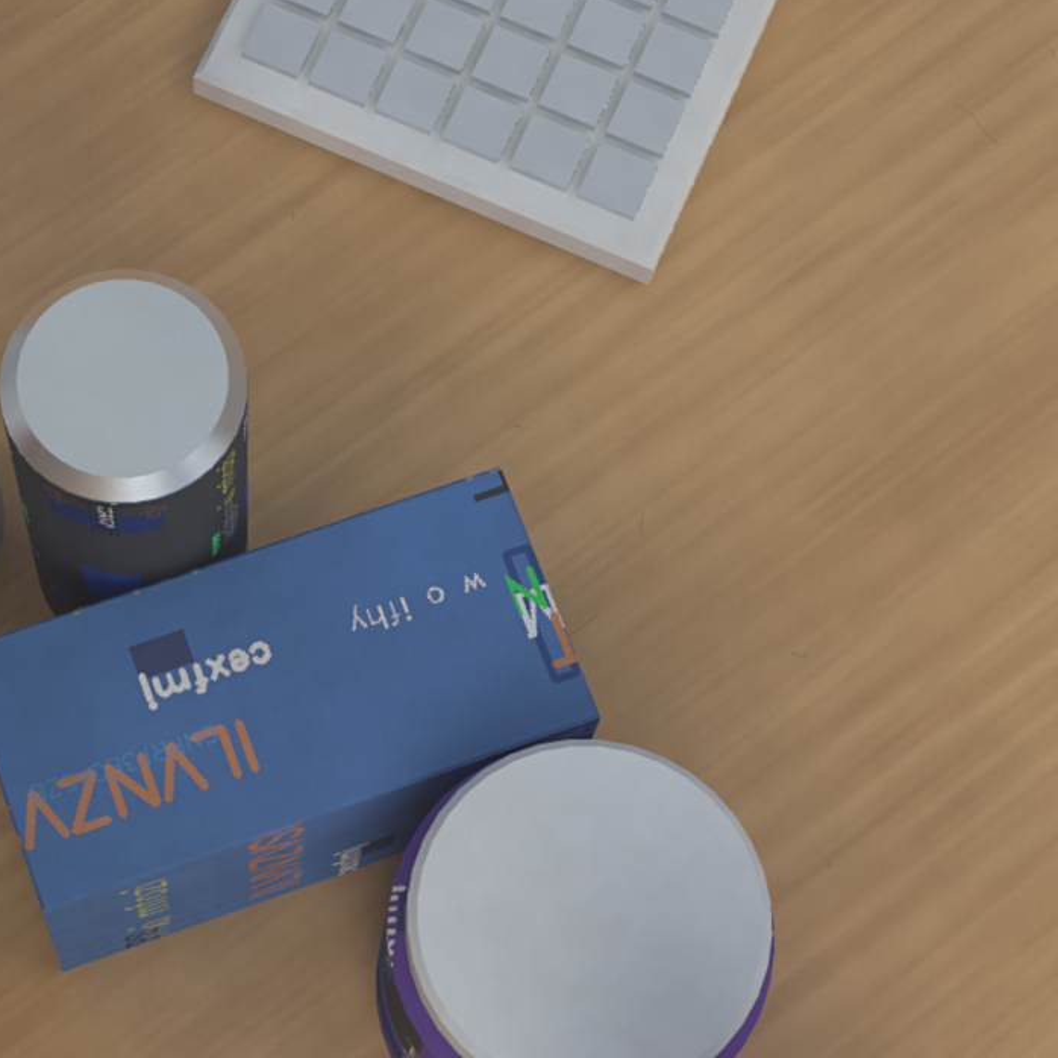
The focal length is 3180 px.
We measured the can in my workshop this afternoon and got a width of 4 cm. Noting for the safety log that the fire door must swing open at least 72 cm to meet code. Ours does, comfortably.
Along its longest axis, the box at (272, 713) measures 10 cm.
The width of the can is 4 cm.
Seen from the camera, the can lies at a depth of 53 cm.
